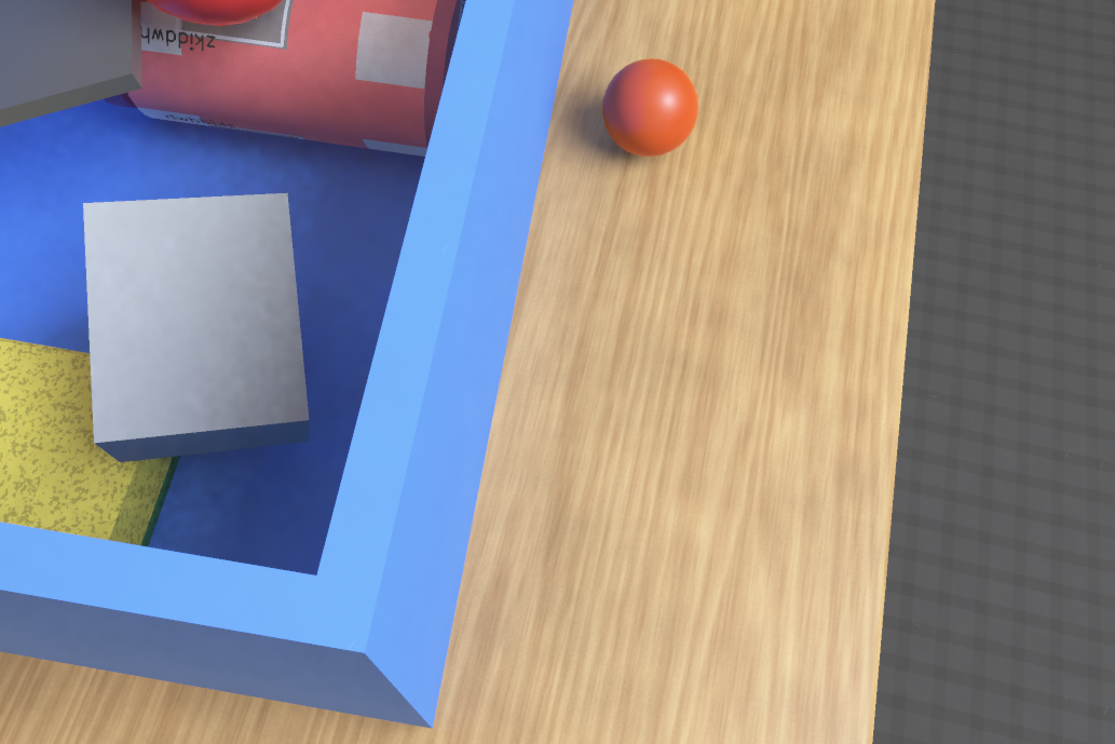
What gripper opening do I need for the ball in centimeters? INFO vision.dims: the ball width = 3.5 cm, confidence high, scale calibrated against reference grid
3.5

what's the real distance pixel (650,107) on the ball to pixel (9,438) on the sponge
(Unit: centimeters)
23.9

